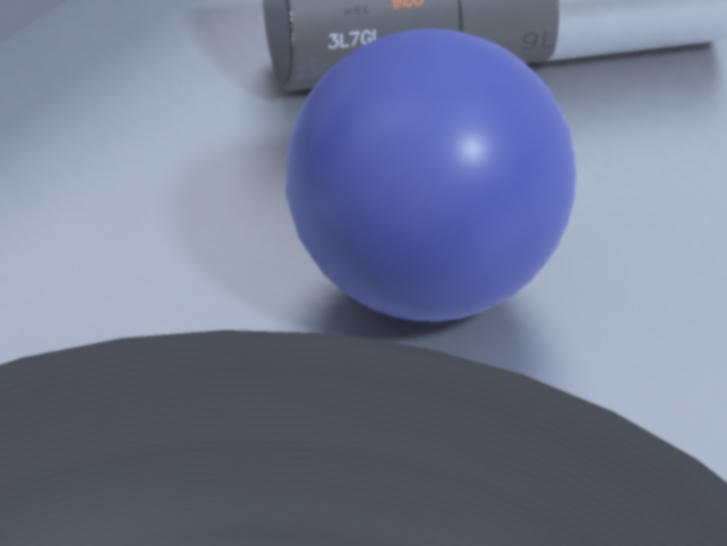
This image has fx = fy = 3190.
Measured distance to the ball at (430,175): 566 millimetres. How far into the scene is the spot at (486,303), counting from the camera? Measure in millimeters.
Roughly 585 millimetres.
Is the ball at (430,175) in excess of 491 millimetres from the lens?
Yes.
